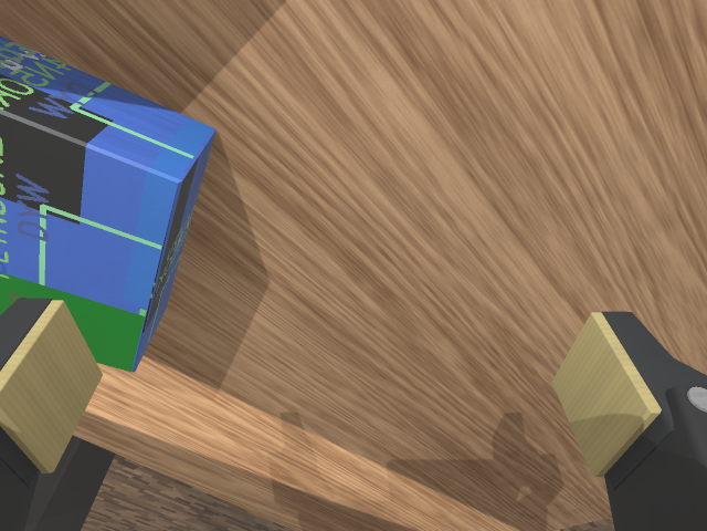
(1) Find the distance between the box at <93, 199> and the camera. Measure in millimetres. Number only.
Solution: 121
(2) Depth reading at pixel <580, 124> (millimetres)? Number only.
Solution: 141
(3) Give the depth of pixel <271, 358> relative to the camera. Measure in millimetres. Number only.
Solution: 222
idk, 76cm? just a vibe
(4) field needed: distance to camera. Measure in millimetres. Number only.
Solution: 222
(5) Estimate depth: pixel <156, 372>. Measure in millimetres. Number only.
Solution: 232
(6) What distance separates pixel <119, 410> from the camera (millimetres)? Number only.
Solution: 257
